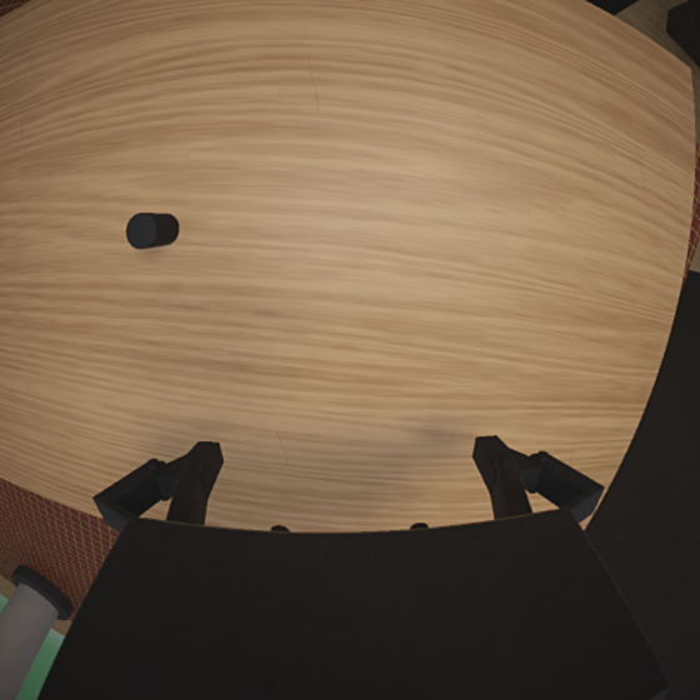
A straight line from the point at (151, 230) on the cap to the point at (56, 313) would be 3.8 inches long.
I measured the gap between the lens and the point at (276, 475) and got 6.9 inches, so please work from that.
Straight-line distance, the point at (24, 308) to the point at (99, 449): 3.7 inches.
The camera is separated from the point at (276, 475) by 6.9 inches.
